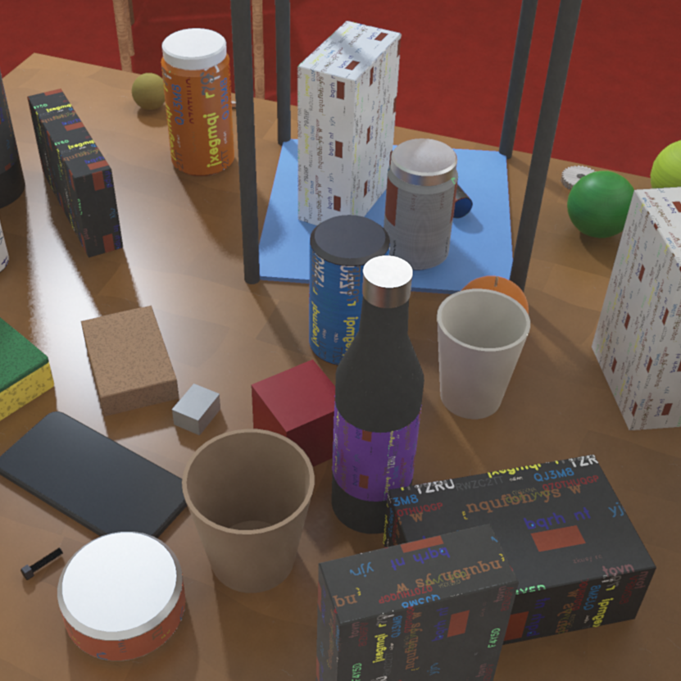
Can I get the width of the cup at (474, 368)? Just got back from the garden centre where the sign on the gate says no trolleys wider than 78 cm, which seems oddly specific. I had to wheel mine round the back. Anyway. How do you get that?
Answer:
Distance ~ 78.6 cm
Edge pixels: (438, 354), (519, 354)
Size in pixels = 519 - 438 = 81 px
Focal length ~ 1000 px
True size = distance * size in pixels / focal length = 78.6 * 81 / 1000 = 6.4 cm
